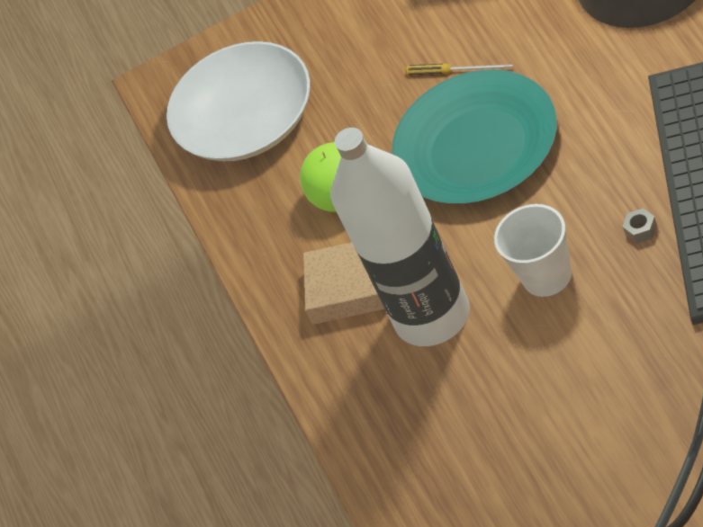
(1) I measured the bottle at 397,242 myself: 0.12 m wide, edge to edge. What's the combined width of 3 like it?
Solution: 0.36 m.
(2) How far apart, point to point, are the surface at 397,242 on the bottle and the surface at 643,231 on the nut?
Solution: 0.42 m.
